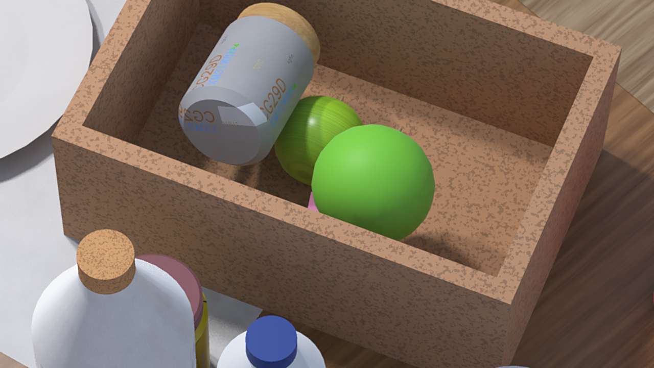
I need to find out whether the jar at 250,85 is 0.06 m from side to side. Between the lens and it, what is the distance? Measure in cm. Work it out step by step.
Physical size: about 6.3 cm
Edge pixels: (208, 58), (294, 108)
Size in the image = sqrt((294 - 208)^2 + (108 - 58)^2) = 99 px
Focal length: about 2750 px
Distance from the camera = focal length * physical size / size in the image = 2750 * 6.3 / 99 = 175.0 cm
